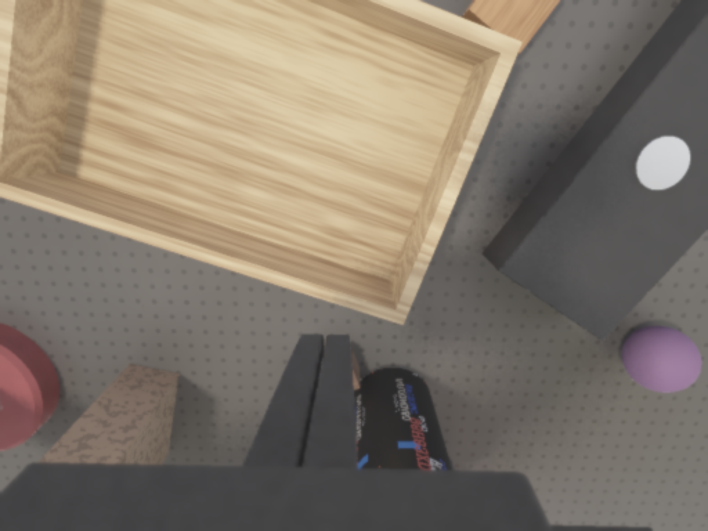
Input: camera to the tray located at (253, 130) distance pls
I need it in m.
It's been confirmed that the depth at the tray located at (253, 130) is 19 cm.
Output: 0.19 metres
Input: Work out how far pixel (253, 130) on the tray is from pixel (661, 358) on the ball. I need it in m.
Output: 0.209 metres
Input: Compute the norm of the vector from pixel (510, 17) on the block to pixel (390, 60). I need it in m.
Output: 0.048 metres
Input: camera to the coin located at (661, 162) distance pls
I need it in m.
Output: 0.169 metres
